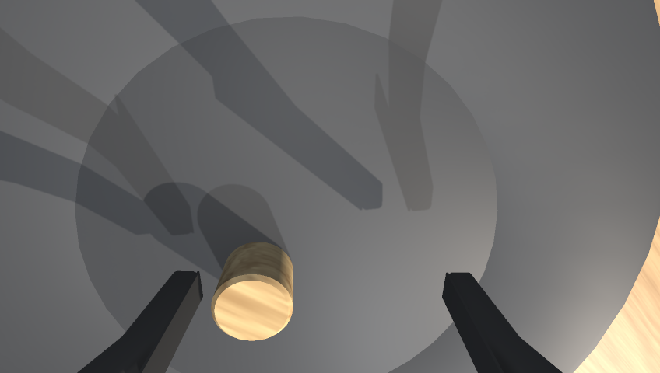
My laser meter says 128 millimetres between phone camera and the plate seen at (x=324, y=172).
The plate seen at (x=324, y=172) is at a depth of 128 millimetres.
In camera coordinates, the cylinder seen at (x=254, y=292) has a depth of 113 millimetres.
